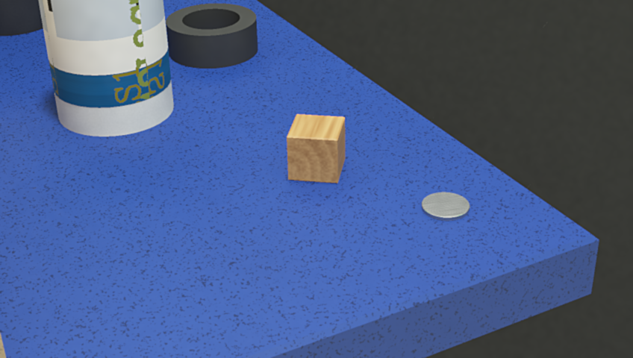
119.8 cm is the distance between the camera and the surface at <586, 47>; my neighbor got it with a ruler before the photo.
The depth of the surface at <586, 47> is 119.8 cm.
